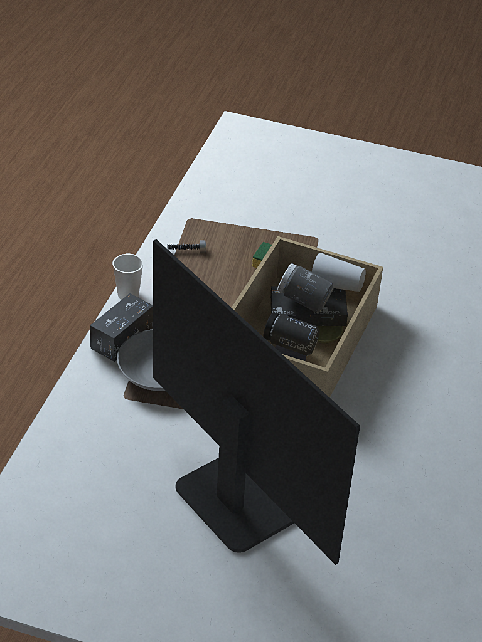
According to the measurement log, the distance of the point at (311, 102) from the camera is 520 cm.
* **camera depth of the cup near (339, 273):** 298 cm
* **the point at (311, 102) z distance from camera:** 520 cm
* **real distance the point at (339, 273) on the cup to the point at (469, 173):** 74 cm
